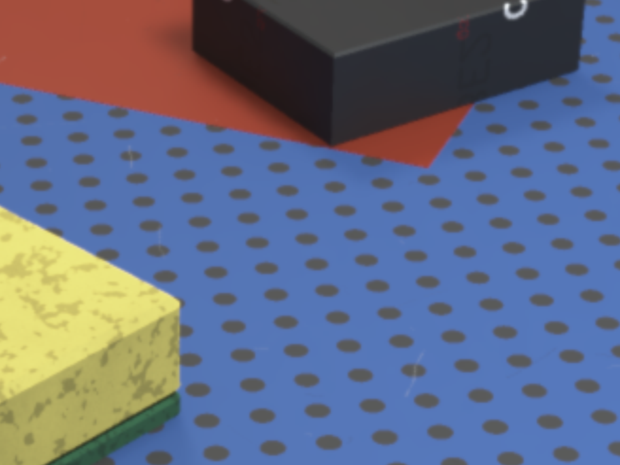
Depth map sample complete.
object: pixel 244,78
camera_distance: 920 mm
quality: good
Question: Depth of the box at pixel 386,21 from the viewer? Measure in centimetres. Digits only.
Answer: 88.8

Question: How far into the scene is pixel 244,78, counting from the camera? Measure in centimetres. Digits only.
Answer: 92

